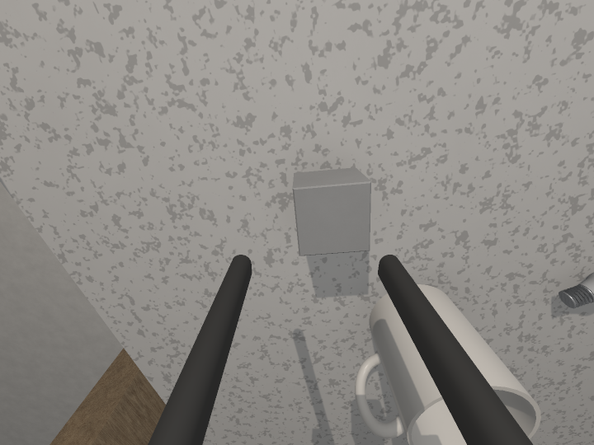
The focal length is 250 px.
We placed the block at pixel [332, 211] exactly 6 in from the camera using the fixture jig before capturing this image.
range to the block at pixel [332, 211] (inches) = 6
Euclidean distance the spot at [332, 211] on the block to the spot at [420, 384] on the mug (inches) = 5
